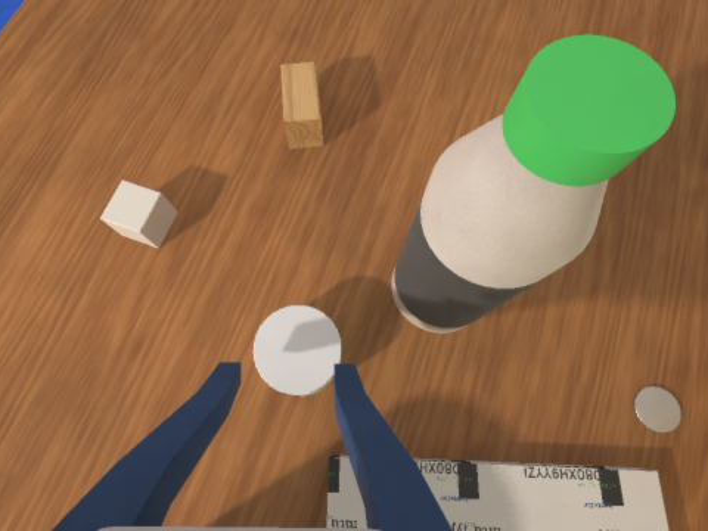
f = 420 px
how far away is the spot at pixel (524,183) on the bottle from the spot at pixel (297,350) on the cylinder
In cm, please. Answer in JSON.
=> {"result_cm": 12.9}
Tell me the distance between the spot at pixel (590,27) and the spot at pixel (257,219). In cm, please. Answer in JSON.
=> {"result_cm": 26}
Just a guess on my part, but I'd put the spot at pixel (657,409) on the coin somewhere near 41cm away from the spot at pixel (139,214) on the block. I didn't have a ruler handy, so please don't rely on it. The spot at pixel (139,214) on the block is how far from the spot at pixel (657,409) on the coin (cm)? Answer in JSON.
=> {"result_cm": 28}
